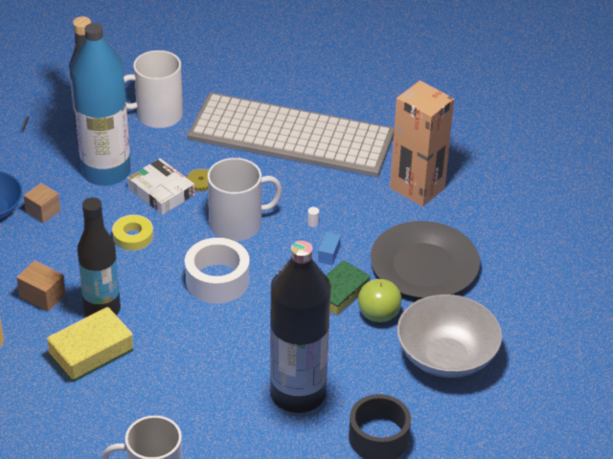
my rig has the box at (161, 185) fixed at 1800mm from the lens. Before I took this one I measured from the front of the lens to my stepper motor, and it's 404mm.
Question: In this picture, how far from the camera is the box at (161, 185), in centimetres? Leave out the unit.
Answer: 180

